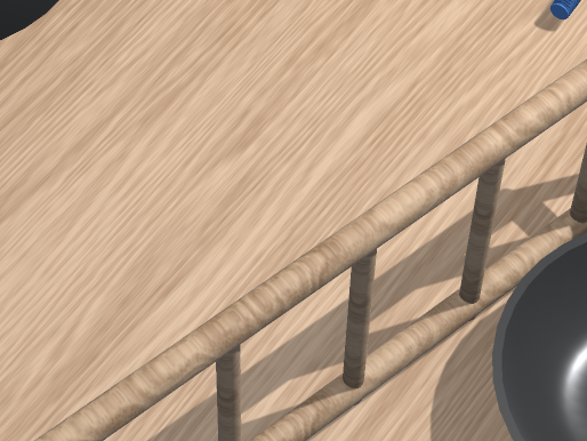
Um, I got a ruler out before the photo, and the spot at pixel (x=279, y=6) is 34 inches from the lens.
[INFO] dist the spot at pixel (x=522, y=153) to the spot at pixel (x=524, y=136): 5.6 inches
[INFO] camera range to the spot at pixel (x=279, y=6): 34 inches
